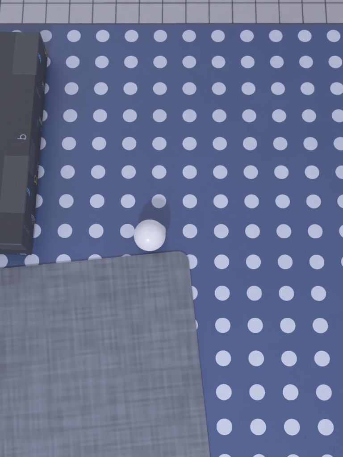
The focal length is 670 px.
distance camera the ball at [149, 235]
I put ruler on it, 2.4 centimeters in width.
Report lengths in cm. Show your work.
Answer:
True size = 2.4 cm, as given
Opposite edges: (134, 235), (165, 235)
Size in the image = 165 - 134 = 31 px
Distance = focal length · true size / size in the image = 670 · 2.4 / 31 = 51.9 cm
